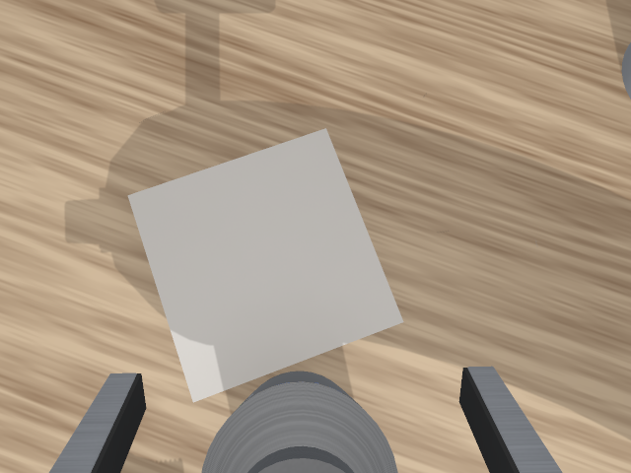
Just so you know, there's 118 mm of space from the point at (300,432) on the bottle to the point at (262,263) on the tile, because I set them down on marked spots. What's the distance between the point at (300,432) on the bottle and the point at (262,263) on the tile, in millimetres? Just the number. 118
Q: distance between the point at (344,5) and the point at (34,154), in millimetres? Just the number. 166
